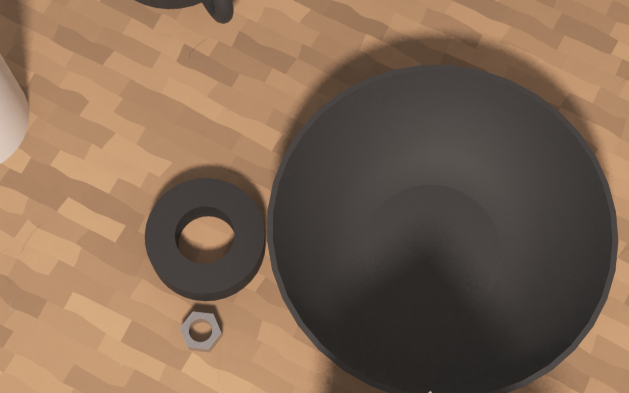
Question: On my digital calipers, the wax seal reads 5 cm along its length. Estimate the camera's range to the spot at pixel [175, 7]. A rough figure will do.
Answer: ~68 cm.

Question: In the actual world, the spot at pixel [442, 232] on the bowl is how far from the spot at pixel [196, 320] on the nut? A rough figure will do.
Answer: ~14 cm.

